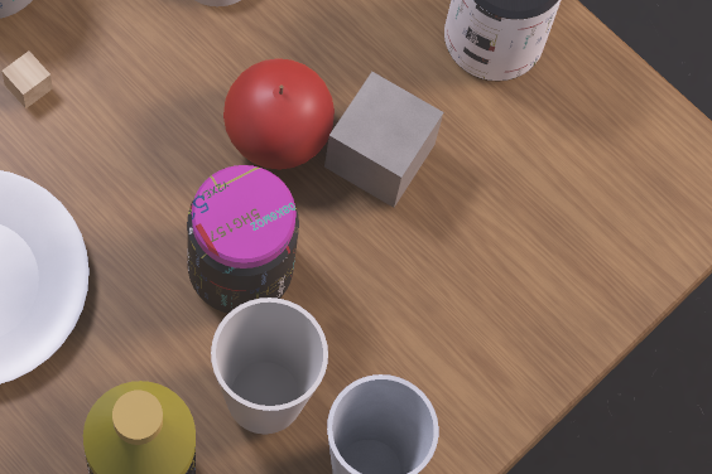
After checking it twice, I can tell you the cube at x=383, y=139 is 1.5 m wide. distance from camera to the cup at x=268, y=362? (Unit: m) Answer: Approx. 1.4 m.
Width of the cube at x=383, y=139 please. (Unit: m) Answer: I think there's been a mix-up: it looks like 0.06 m, not 1.5 m.
